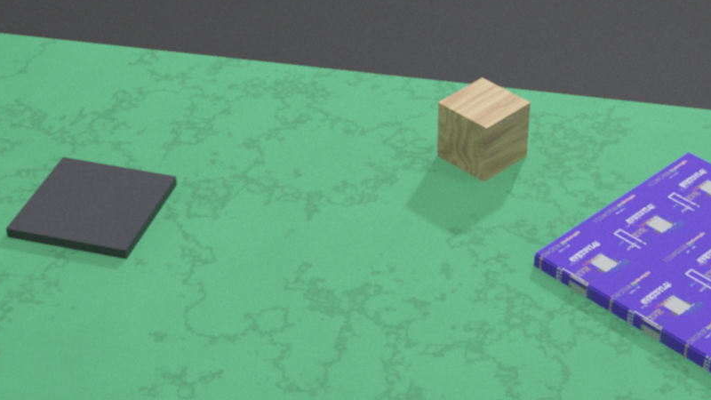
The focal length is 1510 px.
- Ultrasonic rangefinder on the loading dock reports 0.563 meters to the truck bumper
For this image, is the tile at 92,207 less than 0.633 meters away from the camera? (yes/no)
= no
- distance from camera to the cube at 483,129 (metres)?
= 0.913
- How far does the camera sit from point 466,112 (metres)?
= 0.924
